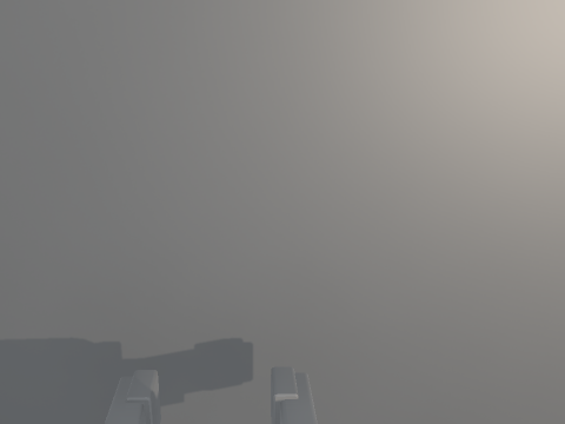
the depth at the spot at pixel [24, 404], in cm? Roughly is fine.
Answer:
around 19 cm
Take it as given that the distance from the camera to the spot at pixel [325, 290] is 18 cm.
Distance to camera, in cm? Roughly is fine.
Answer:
18 cm
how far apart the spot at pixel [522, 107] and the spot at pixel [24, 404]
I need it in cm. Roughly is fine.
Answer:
around 19 cm
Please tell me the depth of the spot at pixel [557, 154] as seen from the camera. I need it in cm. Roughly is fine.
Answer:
around 17 cm
